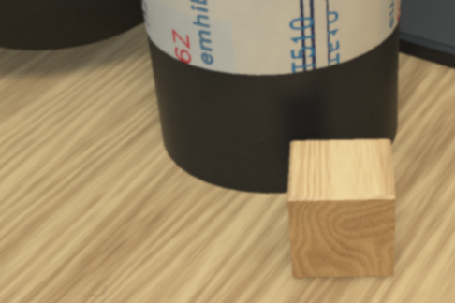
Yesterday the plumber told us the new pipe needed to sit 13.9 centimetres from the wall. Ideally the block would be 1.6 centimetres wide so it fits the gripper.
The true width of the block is 2.7 centimetres.
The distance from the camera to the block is 26.9 centimetres.
